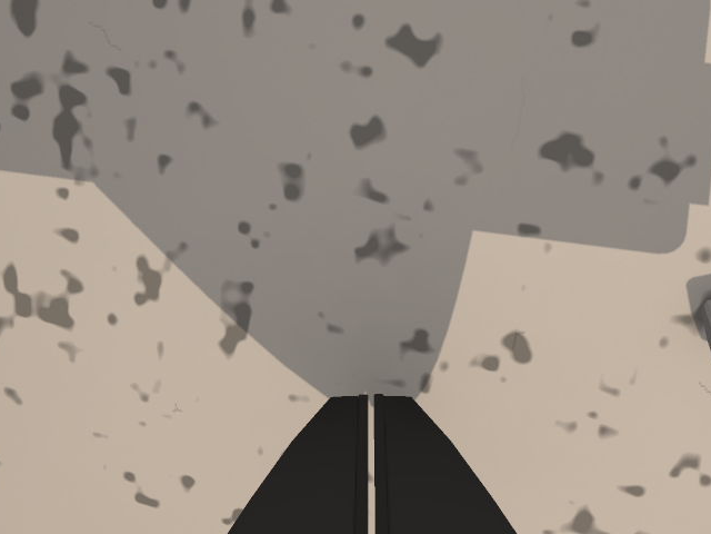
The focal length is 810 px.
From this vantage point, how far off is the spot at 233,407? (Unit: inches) ~5.9 inches
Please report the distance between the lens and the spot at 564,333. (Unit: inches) ~5.2 inches
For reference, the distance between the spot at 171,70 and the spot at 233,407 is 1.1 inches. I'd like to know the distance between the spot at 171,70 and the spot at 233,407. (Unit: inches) 1.1 inches
